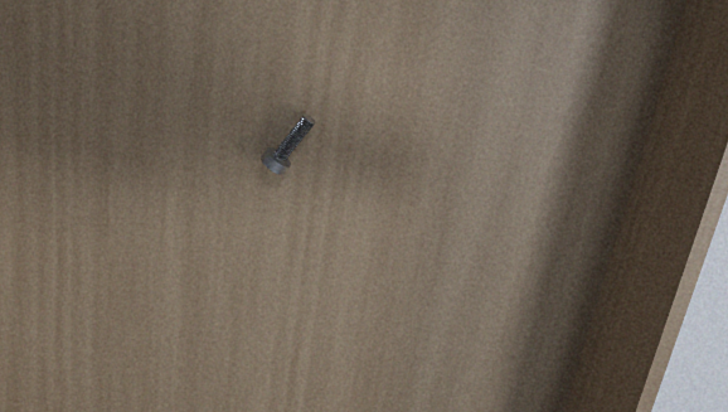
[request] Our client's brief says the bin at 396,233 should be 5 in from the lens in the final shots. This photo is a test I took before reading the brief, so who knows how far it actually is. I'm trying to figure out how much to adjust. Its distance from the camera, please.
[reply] About 9.3 in.
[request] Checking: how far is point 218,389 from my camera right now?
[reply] About 10.5 in.
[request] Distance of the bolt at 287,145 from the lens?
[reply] About 8.7 in.
